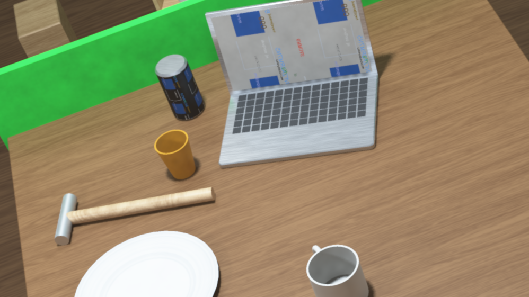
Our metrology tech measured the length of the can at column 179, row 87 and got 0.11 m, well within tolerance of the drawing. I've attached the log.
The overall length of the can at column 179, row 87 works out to 0.11 m.
